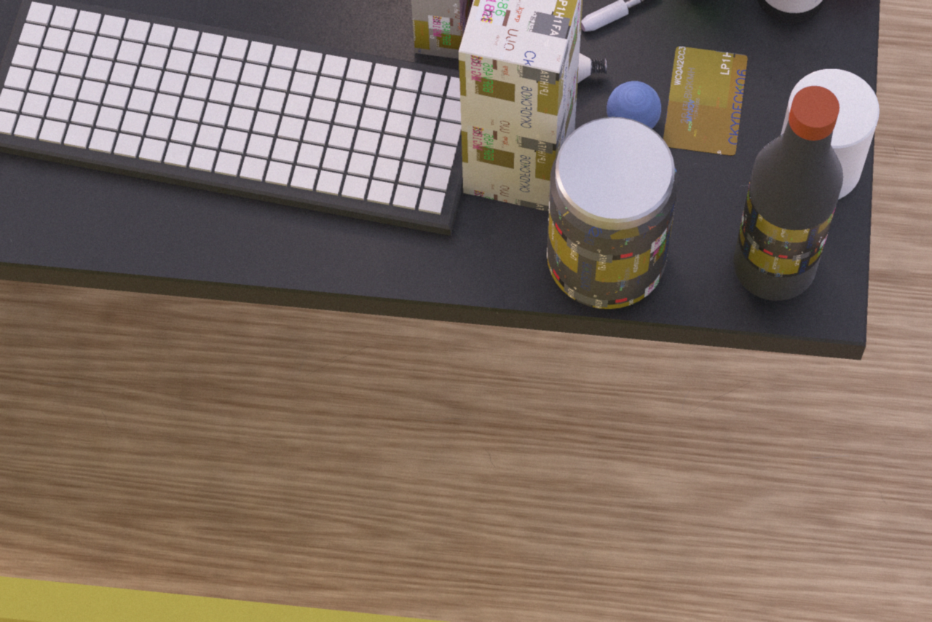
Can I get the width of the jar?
8 cm
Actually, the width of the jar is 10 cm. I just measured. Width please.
10 cm
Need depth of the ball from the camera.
198 cm
